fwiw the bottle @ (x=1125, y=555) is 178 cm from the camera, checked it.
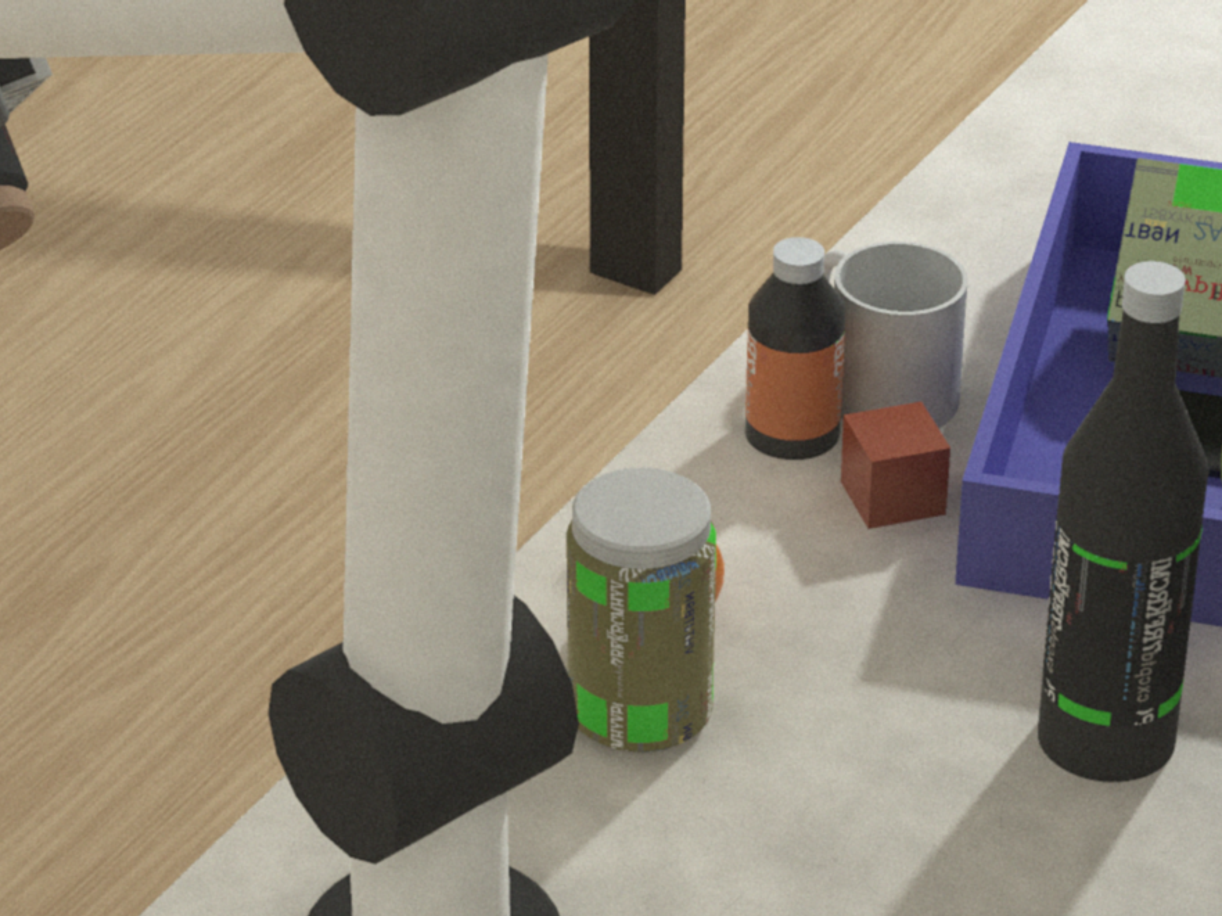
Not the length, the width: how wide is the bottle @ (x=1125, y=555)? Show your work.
Distance = 178.0 cm (from the question)
Endpoints: (1058, 513), (1201, 530)
Size in pixels = sqrt((1201 - 1058)**2 + (530 - 513)**2) = 144 px
Focal length ~ 3710 px
True size = distance * size in pixels / focal length = 178.0 * 144 / 3710 = 6.9 cm
